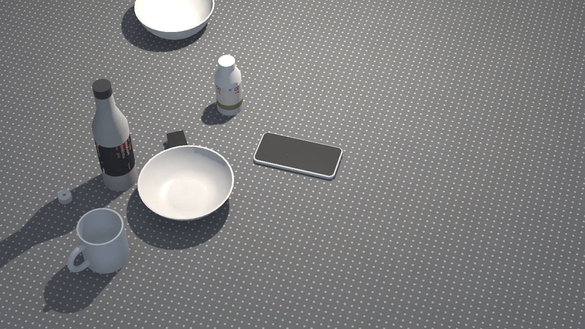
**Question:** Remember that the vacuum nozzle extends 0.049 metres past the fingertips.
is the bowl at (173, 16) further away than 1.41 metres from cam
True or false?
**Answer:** True.

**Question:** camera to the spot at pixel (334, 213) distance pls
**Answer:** That's 1.78 metres.

